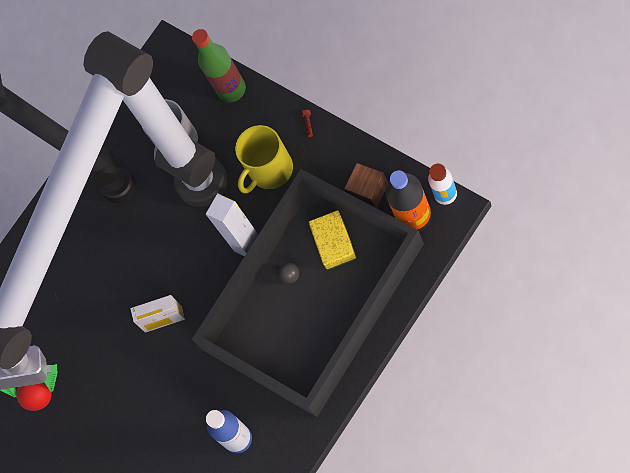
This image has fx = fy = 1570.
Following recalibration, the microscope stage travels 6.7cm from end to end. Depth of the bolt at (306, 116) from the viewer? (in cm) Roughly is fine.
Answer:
Looks like 305cm.
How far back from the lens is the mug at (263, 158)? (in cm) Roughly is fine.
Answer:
The camera is 305cm from the mug at (263, 158).
